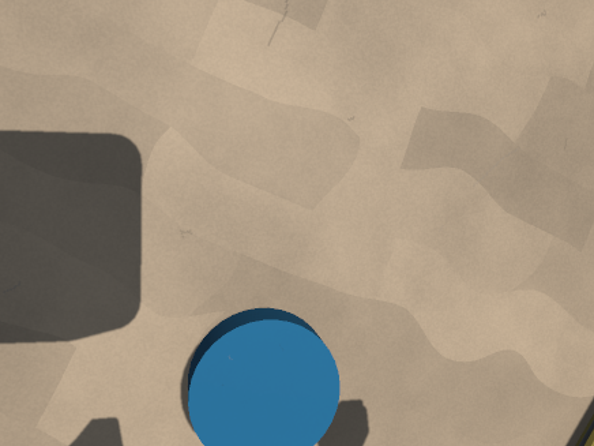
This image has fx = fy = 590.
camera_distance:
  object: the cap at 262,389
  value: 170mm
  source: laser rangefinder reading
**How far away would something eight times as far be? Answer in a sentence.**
That comes to 1360mm.

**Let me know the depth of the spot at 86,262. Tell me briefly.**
Depth: 170mm.

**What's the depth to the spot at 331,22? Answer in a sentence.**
That's 174mm.

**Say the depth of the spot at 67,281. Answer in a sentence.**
That's 170mm.

